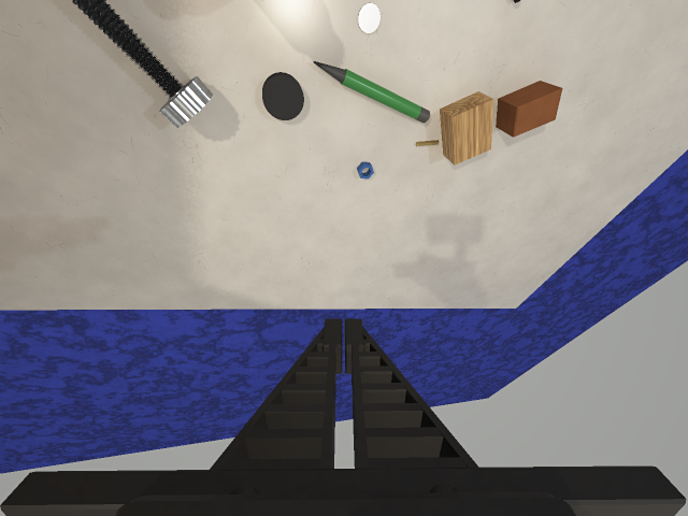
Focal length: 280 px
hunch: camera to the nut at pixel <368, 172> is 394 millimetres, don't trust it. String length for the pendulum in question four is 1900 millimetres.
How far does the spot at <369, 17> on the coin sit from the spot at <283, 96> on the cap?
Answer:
~110 millimetres
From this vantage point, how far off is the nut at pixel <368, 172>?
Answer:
~381 millimetres
